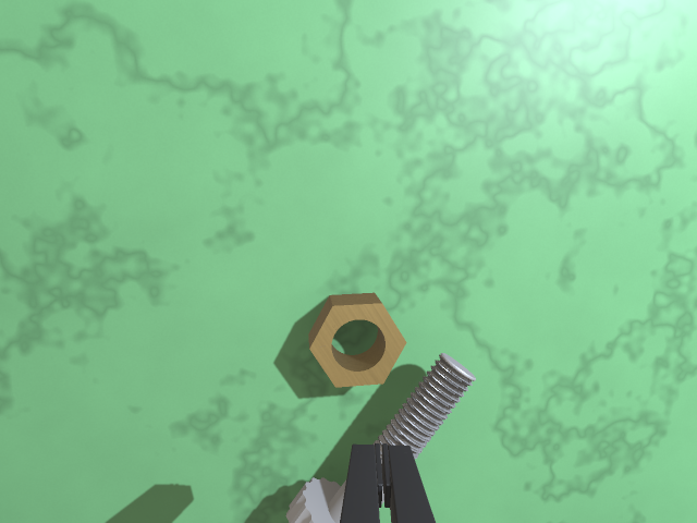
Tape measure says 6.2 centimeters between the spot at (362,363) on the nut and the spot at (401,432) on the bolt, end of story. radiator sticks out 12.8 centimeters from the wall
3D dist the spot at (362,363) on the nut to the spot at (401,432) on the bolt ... 6.2 centimeters
